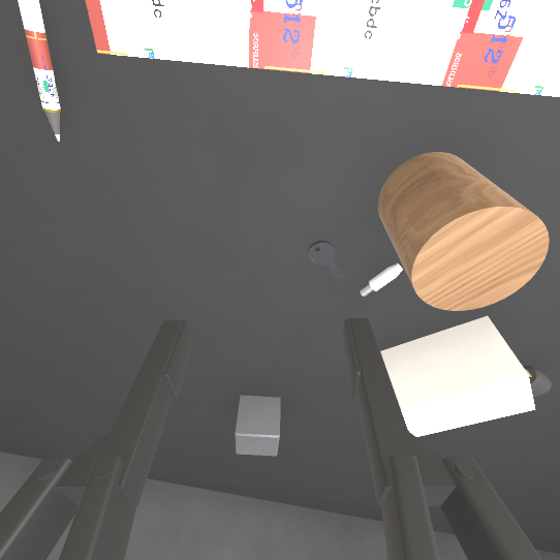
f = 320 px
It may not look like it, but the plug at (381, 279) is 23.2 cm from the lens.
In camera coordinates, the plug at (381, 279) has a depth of 23.2 cm.
